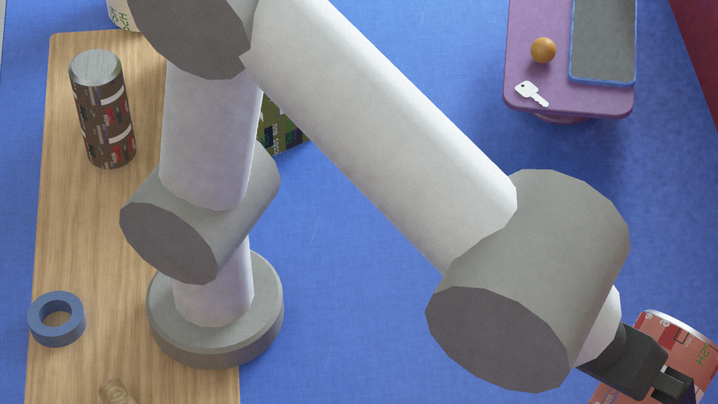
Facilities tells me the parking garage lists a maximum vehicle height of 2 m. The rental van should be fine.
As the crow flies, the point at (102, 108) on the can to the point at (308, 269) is 0.26 m.
